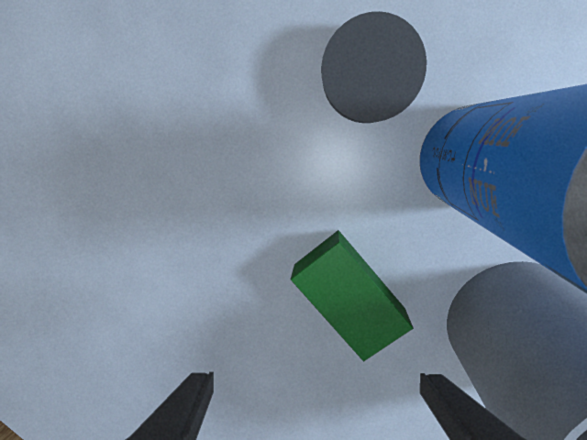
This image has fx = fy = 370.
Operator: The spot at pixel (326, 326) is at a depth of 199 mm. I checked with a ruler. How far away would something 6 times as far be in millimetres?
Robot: Going by the figure you gave, it's 1194 mm.
